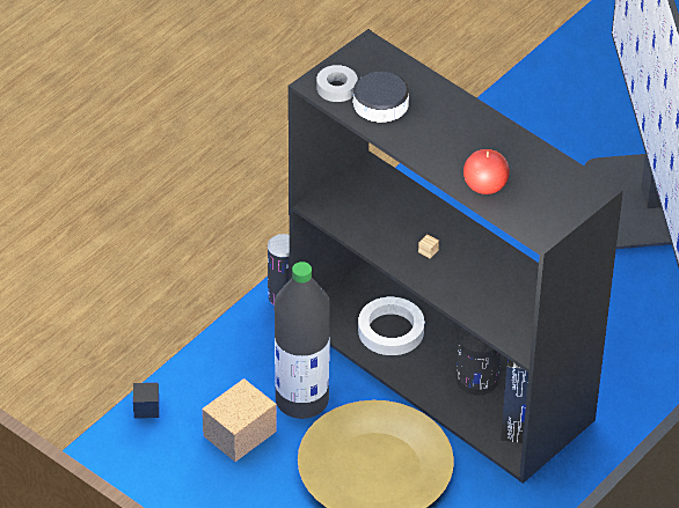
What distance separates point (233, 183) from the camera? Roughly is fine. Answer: 5.7 metres
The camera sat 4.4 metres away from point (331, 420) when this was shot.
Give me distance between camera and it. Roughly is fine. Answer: 4.4 metres
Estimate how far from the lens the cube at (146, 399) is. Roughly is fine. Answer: 4.4 metres
